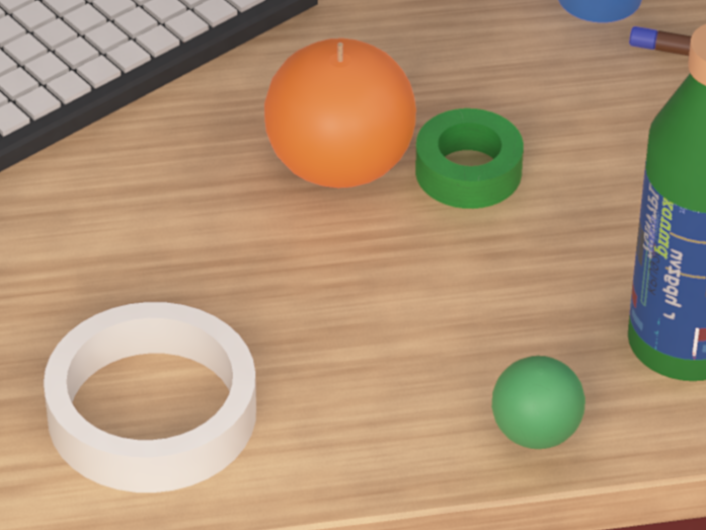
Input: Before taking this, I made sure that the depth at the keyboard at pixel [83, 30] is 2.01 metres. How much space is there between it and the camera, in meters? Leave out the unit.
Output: 2.01
